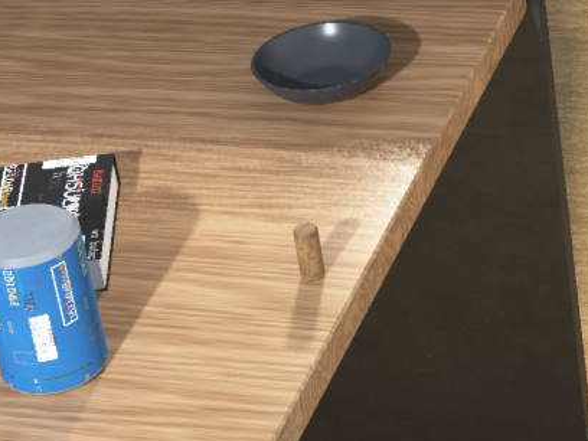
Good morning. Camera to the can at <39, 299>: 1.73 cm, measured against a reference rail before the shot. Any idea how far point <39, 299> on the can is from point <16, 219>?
They're about 0.06 m apart.

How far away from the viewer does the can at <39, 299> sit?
That 1.73 cm doesn't fit this picture. I'd estimate 1.73 m.

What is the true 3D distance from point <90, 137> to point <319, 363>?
Looks like 0.38 m.

